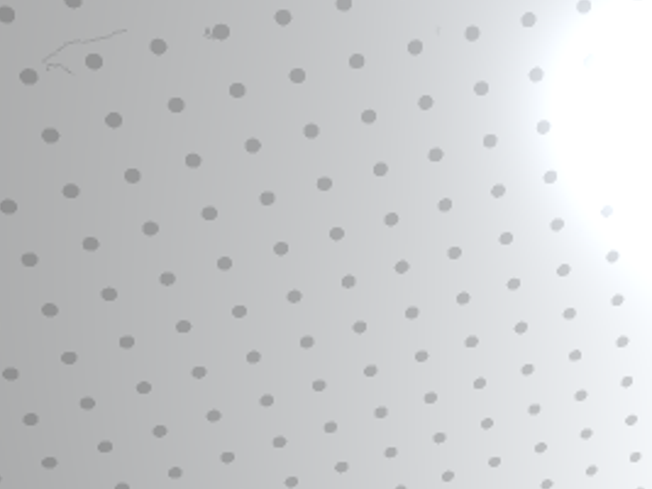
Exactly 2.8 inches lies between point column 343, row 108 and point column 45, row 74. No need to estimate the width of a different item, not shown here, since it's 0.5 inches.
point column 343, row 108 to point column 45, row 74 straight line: 2.8 inches.
